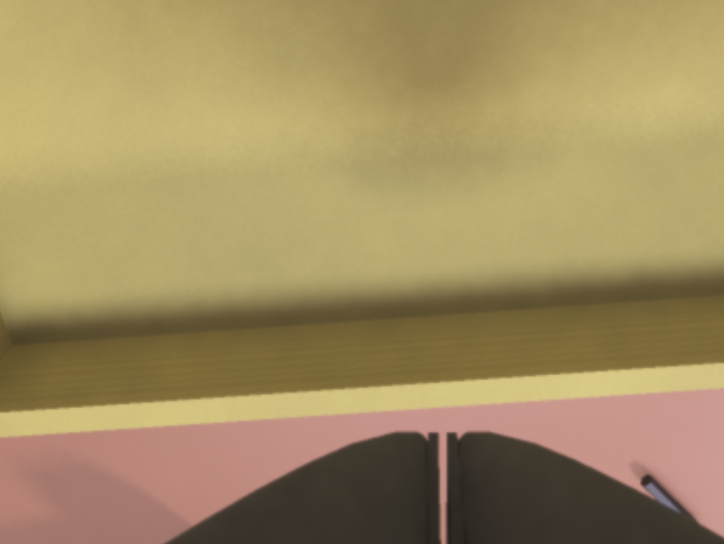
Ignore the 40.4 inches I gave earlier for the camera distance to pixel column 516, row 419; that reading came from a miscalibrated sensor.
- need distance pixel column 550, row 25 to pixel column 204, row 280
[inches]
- 3.6 inches
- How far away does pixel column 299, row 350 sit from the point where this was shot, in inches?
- 7 inches
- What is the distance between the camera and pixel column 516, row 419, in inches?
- 7.9 inches
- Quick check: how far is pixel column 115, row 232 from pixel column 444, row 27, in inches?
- 3.2 inches
